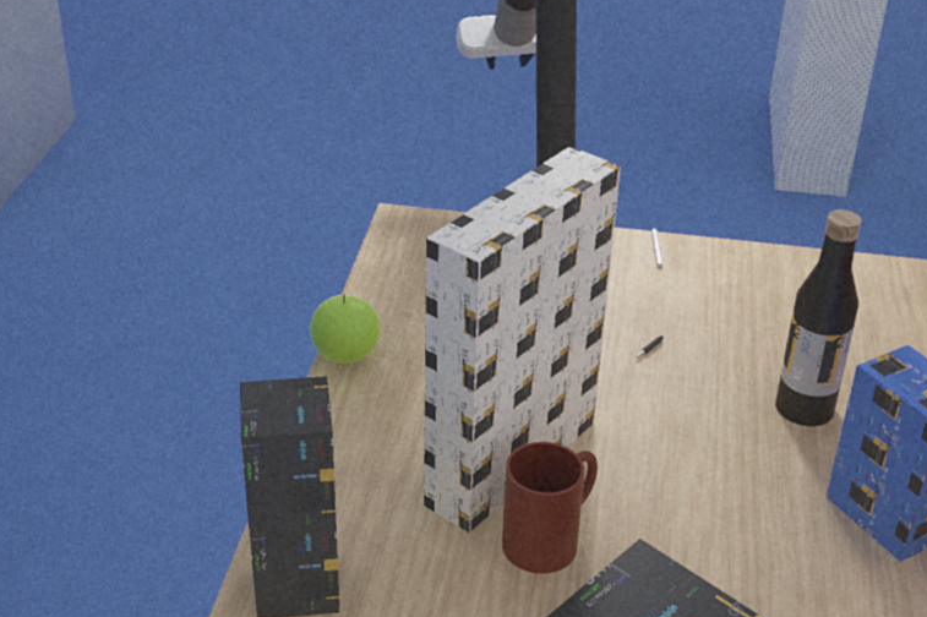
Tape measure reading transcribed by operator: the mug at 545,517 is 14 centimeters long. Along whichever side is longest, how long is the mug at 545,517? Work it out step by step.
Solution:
True size = 14.0 cm (your figure)
No estimate is needed, so the answer is 14.0 cm.
